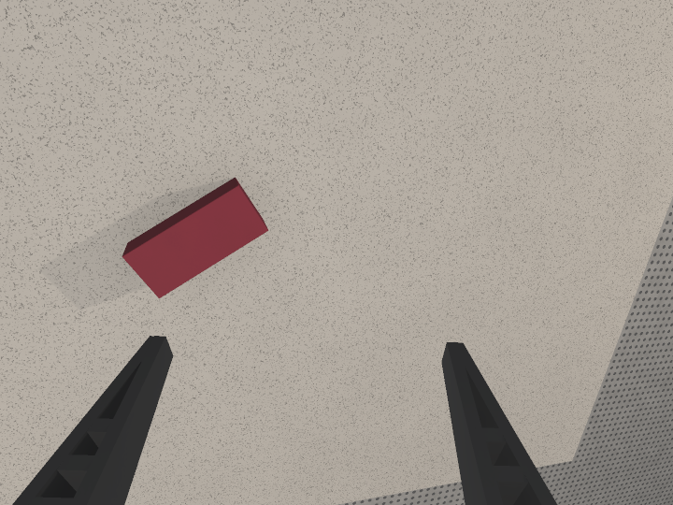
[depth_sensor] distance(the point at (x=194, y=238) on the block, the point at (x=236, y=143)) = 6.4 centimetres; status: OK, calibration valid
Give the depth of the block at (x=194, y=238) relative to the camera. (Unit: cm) The camera is 25.7 centimetres from the block at (x=194, y=238).
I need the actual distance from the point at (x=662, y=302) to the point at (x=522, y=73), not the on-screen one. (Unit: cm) Straight line: 167.3 centimetres.
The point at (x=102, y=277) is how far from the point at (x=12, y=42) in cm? I get 13.4 centimetres.
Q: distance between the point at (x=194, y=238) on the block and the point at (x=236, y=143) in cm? You said it's 6.4 centimetres.
